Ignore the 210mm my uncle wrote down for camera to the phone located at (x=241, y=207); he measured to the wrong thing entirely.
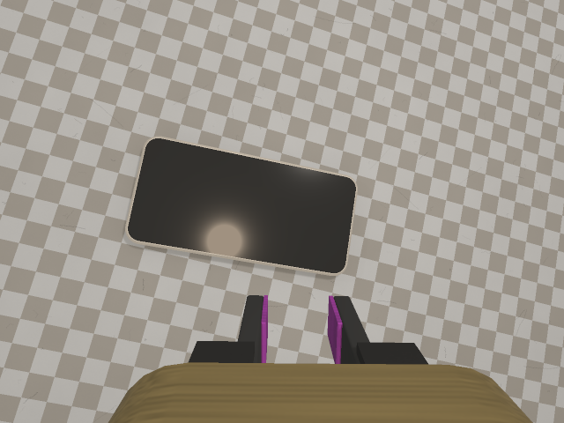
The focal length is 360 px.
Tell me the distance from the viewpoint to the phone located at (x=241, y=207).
About 249mm.
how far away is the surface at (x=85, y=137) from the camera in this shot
About 244mm.
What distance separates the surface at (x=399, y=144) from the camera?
About 284mm.
